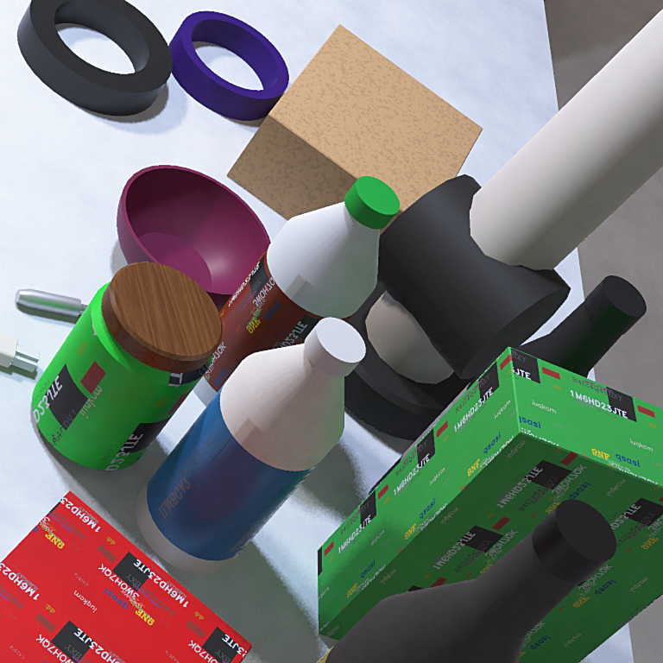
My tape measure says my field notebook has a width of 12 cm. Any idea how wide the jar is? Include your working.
Distance ≈ 96.6 cm
Endpoints: (72, 330), (181, 402)
Apparent span = √((181 − 72)² + (402 − 330)²) = 131 px
Focal length ≈ 1700 px
Real span = distance × apparent span / focal length = 96.6 × 131 / 1700 = 7.4 cm
